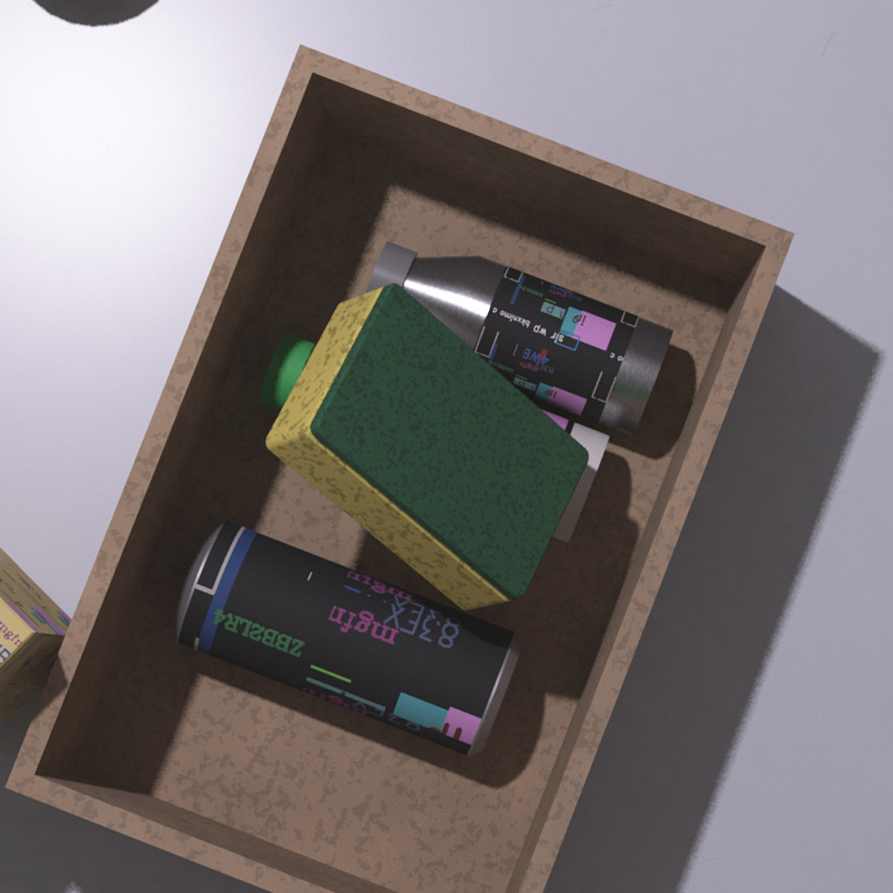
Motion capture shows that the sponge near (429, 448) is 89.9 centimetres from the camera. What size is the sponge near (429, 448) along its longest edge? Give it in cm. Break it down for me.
Distance from the camera = 89.9 cm, as given
Edges: (313, 350), (548, 544)
Span in pixels = √((548 − 313)² + (544 − 350)²) = 305 px
Focal length ≈ 3020 px
Real span = distance from the camera × span in pixels / focal length = 89.9 × 305 / 3020 = 9.1 cm
